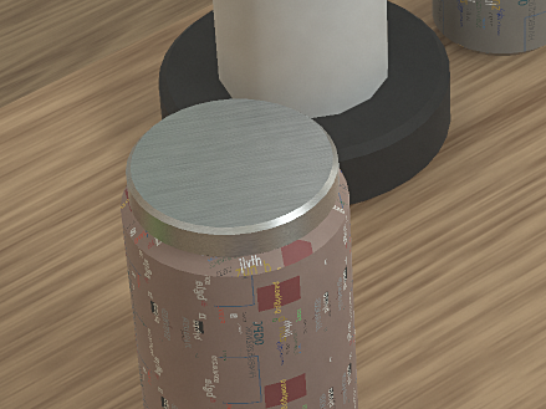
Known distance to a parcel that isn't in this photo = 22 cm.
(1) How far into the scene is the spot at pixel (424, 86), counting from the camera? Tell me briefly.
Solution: Somewhere near 126 cm.
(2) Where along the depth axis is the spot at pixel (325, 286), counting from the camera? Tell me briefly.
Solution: Estimated at 104 cm.
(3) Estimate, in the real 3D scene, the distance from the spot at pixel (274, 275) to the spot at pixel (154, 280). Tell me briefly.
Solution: Close to 5 cm.
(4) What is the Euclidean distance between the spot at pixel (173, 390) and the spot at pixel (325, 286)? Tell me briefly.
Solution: Looks like 8 cm.
